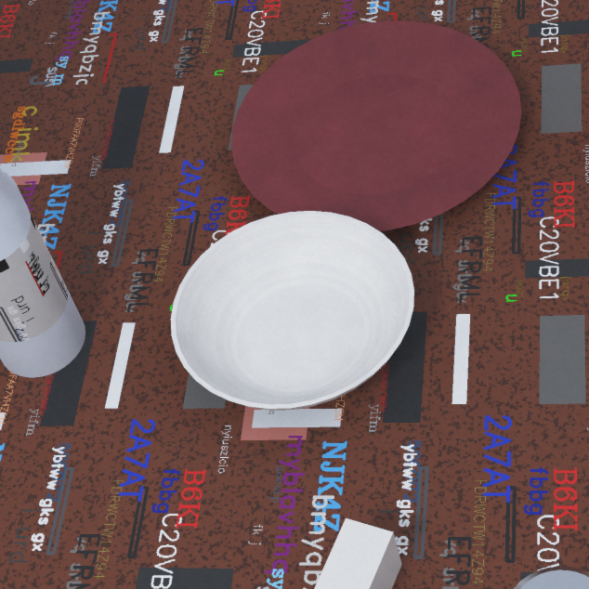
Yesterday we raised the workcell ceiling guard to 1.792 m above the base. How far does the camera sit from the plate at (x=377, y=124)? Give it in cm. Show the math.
Real size ≈ 20.0 cm
Endpoints: (243, 100), (513, 145)
Size in the image = √((513 - 243)² + (145 - 100)²) = 274 px
Focal length ≈ 1510 px
Distance from the camera = focal length × real size / size in the image = 1510 × 20.0 / 274 = 110.2 cm
